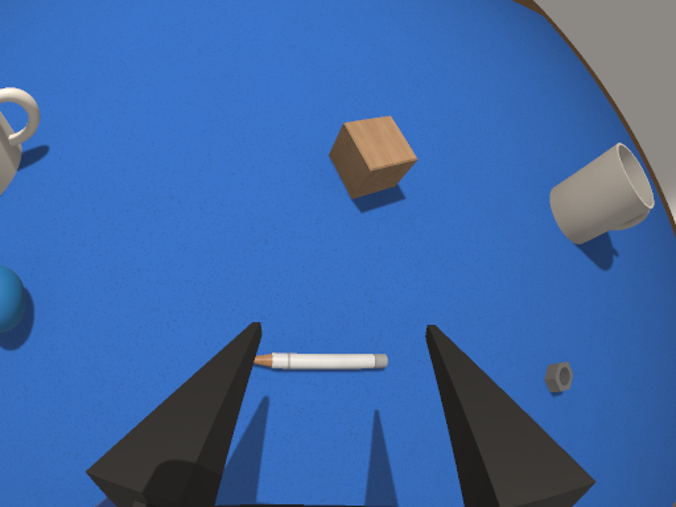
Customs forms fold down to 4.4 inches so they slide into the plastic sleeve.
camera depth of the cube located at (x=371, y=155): 8.6 inches
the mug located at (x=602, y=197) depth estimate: 10.2 inches
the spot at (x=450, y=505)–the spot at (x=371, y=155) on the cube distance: 10.2 inches
